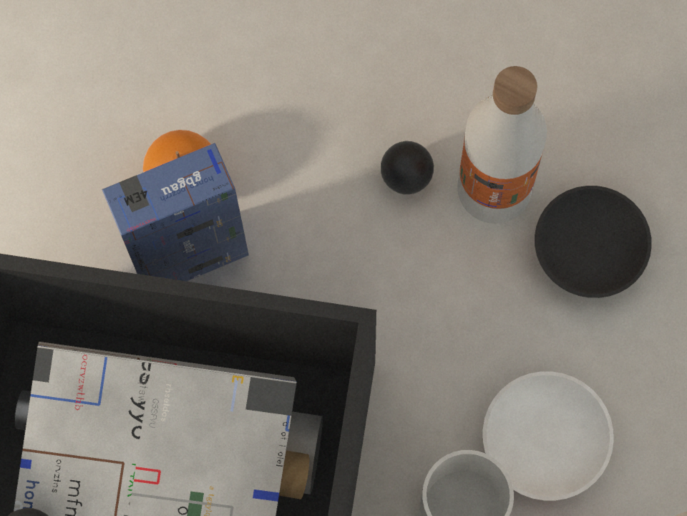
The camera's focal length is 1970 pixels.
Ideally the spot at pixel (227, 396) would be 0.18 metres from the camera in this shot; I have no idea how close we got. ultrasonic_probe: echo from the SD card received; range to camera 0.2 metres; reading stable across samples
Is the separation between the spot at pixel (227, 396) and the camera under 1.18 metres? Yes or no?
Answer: no
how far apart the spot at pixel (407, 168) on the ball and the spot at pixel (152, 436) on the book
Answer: 0.31 metres
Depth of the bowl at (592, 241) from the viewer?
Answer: 1.58 metres
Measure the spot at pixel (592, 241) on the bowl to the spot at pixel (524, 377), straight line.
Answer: 0.13 metres
